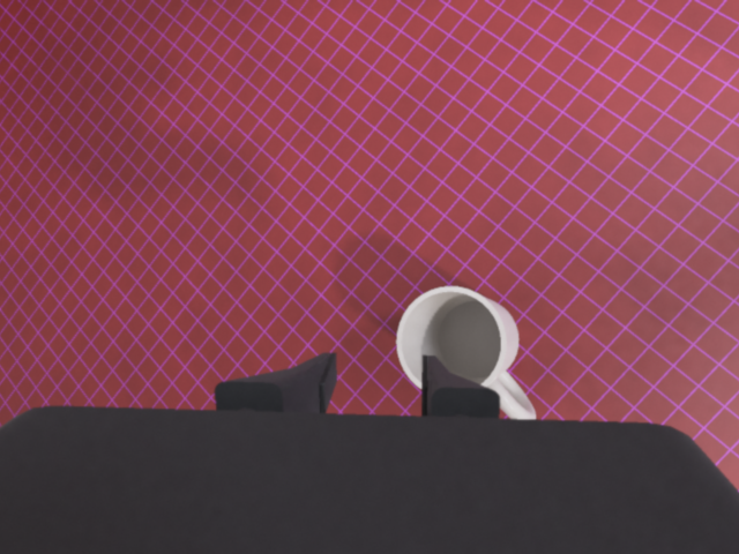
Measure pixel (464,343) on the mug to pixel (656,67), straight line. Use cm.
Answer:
26cm
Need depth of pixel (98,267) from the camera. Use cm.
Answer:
53.8cm
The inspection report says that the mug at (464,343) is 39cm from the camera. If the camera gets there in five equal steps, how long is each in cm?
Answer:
7.8cm
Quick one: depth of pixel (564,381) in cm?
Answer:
36.4cm
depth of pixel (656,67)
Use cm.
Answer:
36.2cm
